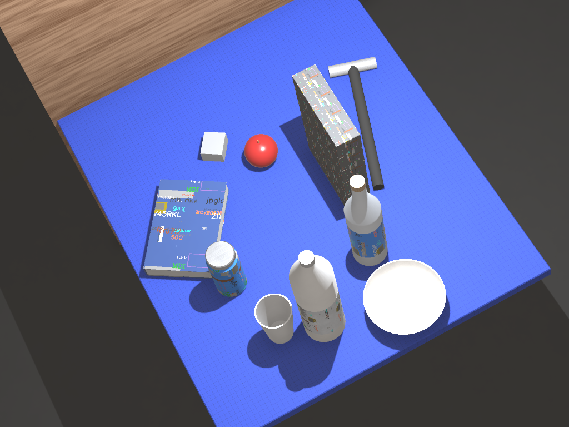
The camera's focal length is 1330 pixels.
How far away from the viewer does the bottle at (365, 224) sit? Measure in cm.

267 centimetres

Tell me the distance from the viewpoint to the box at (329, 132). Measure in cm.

266 centimetres

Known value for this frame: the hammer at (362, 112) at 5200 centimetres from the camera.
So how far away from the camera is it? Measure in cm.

That 5200 centimetres doesn't fit this picture. I'd estimate 299 centimetres.

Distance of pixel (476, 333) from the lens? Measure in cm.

341 centimetres

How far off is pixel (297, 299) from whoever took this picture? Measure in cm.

262 centimetres

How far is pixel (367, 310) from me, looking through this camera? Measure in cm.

274 centimetres

